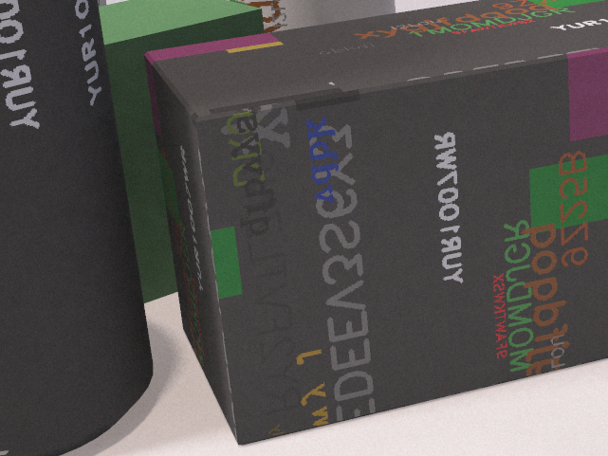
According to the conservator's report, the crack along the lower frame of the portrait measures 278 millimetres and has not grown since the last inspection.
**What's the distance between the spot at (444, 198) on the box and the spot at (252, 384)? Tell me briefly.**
58 millimetres

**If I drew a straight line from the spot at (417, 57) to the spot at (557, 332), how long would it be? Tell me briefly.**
Estimated: 72 millimetres.

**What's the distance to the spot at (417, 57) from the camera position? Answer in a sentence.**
Its depth is about 288 millimetres.

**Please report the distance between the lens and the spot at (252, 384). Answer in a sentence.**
It's roughly 284 millimetres from the lens.

